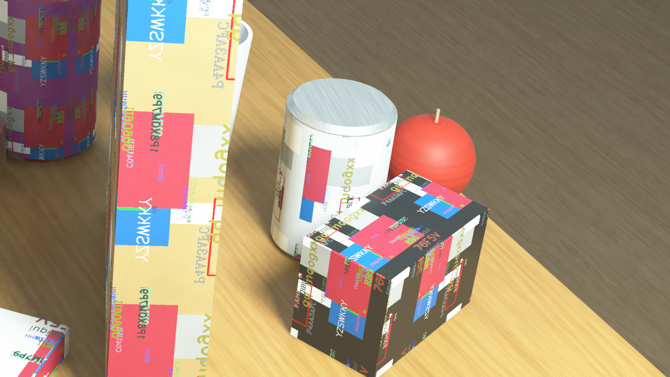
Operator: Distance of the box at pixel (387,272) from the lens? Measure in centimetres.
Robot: Somewhere near 85.6 centimeters.
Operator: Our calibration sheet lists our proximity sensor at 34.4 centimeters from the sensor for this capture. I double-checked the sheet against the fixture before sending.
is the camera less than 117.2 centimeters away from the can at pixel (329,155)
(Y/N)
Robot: Y
